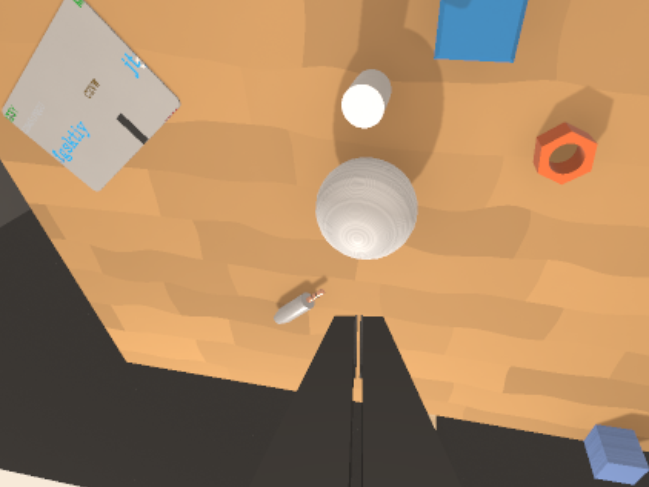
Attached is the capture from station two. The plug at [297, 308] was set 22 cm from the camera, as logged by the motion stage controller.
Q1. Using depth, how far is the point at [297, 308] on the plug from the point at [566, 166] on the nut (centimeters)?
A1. I get 15.5 cm.

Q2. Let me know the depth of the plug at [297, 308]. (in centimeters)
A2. It's 22 cm away.

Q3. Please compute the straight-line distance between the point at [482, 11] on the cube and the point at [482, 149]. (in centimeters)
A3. Straight line: 5.8 cm.

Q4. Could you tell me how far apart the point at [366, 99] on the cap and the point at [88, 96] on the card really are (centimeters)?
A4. I get 13.3 cm.

